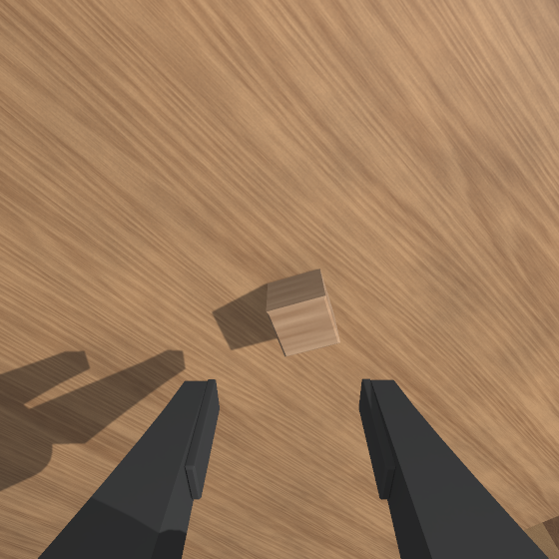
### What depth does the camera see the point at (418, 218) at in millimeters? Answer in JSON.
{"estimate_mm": 152}

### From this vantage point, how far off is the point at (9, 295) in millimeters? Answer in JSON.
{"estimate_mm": 171}

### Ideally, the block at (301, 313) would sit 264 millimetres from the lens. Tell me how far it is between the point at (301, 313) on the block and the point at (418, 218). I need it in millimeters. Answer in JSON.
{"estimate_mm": 64}

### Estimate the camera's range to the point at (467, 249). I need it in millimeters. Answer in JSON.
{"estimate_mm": 159}

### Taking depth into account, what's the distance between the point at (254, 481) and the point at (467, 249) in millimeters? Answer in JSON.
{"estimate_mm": 200}

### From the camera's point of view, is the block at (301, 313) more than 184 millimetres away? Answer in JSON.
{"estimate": false}

